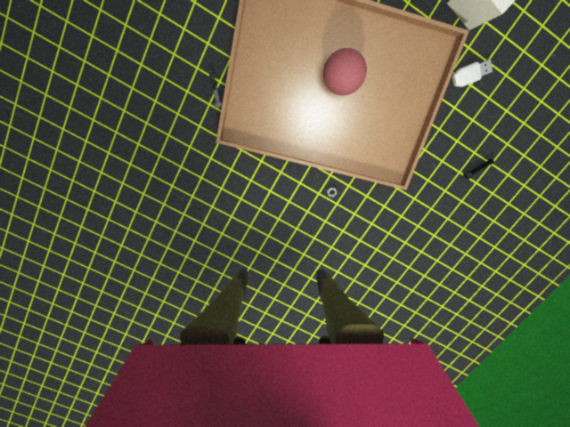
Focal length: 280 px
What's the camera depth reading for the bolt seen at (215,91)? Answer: Roughly 11 inches.
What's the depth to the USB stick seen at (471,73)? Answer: Roughly 10.8 inches.
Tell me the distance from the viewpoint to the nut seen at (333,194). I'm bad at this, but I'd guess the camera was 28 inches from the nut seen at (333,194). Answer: Roughly 12.5 inches.
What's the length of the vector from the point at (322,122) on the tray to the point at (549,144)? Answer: Roughly 9.9 inches.
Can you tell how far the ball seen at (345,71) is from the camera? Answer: Roughly 9.6 inches.
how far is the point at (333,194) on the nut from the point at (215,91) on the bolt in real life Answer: Roughly 6.5 inches.
